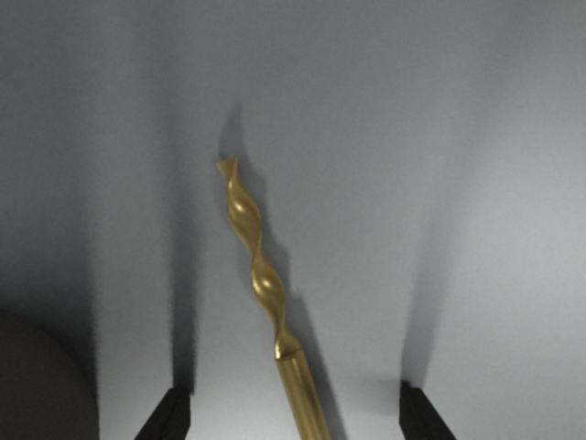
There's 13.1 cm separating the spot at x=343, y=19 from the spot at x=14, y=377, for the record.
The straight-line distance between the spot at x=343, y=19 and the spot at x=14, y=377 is 13.1 cm.
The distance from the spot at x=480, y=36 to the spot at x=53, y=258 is 14.1 cm.
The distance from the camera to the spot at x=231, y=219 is 13 cm.
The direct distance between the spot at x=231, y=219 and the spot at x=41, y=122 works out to 6.3 cm.
